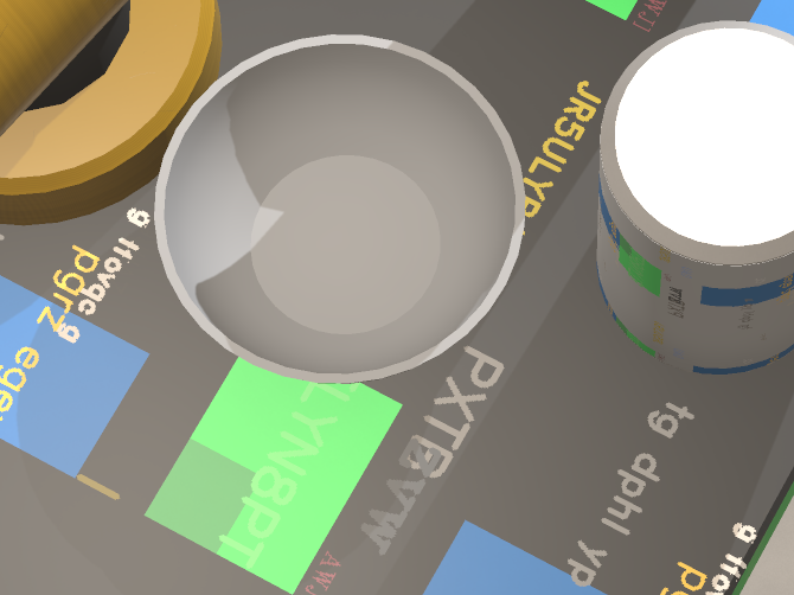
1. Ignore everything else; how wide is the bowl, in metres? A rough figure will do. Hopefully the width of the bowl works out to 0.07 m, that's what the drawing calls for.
0.11 m
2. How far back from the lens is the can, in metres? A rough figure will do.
1.07 m
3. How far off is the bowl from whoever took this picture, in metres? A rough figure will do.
1.19 m
